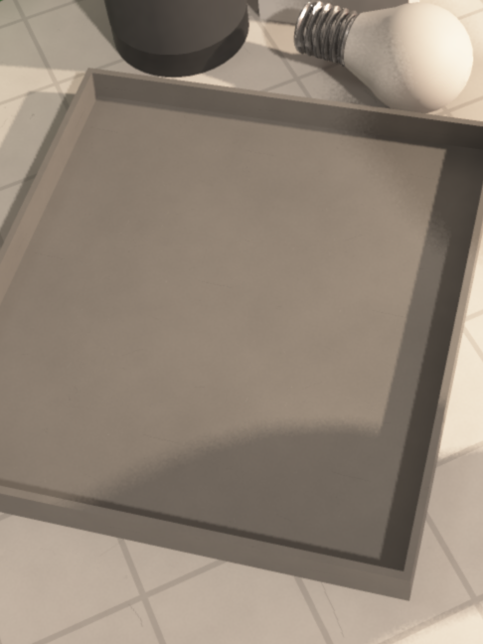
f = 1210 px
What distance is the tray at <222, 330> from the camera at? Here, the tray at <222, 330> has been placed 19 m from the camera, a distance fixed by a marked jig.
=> Roughly 19.4 in. The 19 m figure must have the wrong number or unit.
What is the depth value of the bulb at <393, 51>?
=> about 20.4 in
